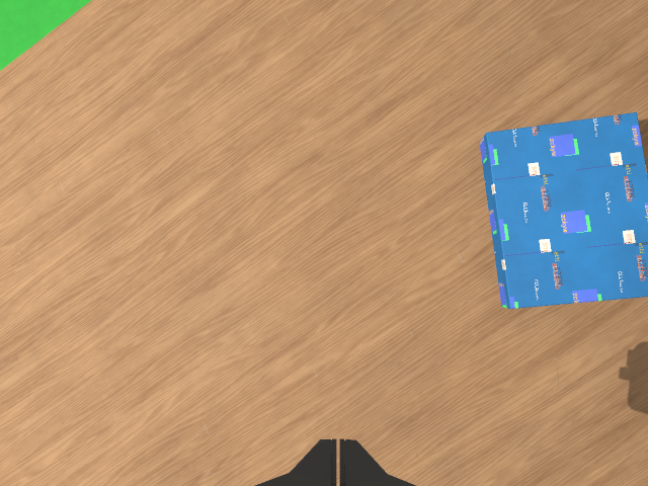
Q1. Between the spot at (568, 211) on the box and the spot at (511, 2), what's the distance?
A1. 230 millimeters

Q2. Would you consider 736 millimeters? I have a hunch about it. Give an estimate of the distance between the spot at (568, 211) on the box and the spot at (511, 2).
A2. 230 millimeters

